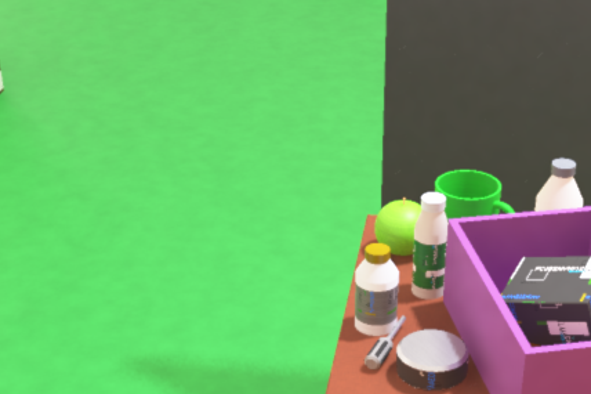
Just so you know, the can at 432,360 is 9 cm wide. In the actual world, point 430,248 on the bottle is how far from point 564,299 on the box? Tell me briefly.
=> Straight line: 27 cm.
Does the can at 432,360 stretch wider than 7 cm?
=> Yes
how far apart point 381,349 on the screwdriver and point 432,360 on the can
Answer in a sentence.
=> It comes to 8 cm.
